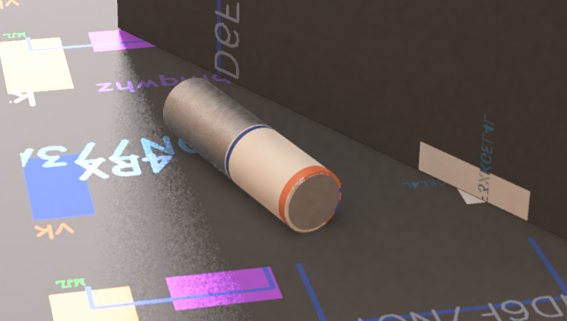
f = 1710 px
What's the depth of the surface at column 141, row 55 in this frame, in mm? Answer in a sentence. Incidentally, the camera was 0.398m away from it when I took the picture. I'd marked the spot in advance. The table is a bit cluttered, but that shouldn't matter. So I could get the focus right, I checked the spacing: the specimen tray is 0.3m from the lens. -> The camera is 398 millimeters from the surface at column 141, row 55.
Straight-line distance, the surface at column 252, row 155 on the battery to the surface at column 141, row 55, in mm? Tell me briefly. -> Straight line: 74 millimeters.
